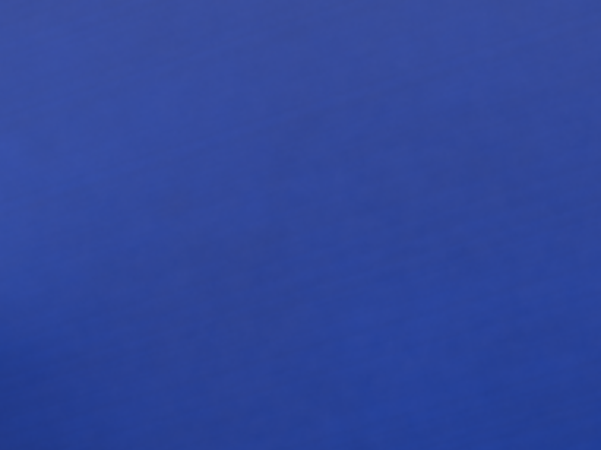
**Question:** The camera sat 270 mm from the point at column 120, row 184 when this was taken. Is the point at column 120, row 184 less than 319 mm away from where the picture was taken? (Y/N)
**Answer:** Y

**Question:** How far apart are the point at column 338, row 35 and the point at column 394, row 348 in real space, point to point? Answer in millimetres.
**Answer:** 71

